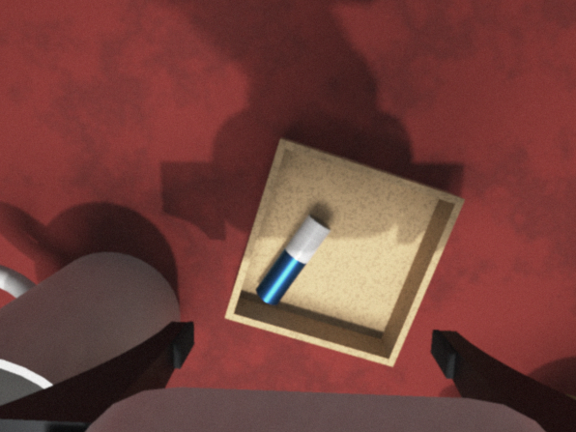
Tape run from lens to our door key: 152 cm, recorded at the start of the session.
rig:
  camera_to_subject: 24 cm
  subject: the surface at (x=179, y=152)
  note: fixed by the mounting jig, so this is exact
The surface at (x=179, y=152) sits 24 cm from the camera.
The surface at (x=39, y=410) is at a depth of 10 cm.
